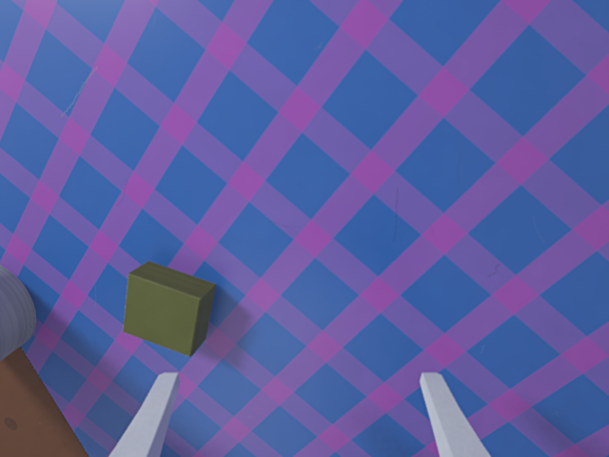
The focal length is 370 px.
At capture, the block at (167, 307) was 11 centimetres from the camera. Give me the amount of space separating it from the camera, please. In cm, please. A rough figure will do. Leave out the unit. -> 11
